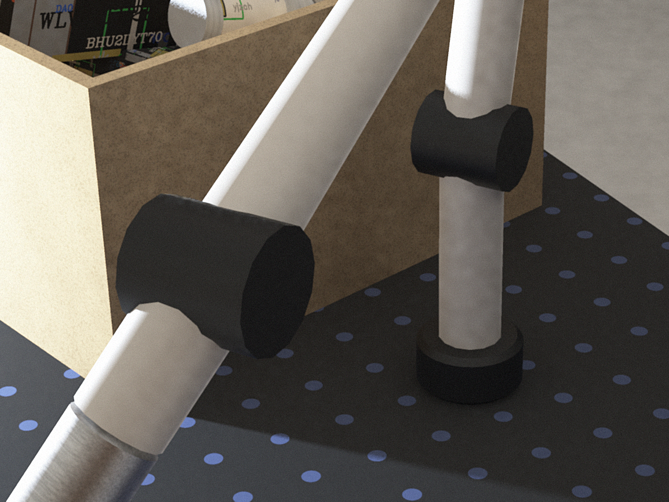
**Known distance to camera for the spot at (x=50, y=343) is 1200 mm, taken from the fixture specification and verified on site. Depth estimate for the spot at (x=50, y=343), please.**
1200 mm

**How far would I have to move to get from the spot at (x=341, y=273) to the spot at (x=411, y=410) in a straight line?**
154 mm

